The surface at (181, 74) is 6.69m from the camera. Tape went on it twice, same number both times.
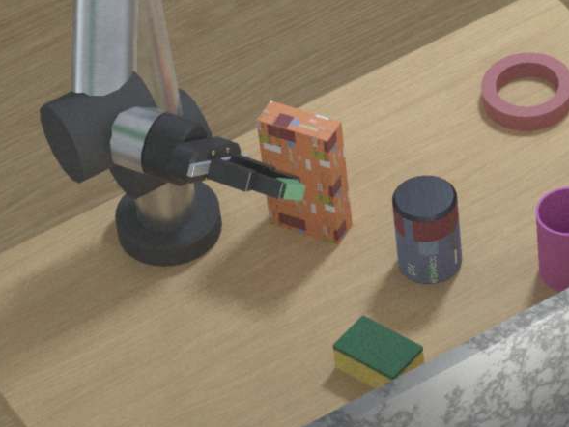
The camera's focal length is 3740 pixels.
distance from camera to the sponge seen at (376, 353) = 4.7m.
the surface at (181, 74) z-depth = 6.69m.
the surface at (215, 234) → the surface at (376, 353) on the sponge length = 0.33m.
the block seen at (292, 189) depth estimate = 4.44m.
